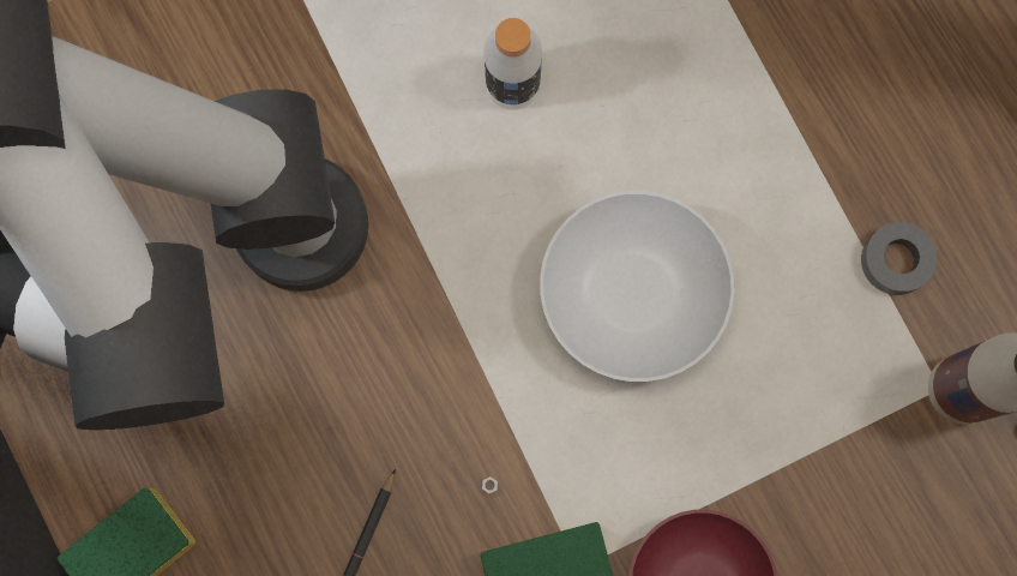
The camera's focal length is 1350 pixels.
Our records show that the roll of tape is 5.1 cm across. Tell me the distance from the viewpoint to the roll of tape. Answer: about 89.7 cm
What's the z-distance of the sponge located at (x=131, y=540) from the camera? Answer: about 85.3 cm
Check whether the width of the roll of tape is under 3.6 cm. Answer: no
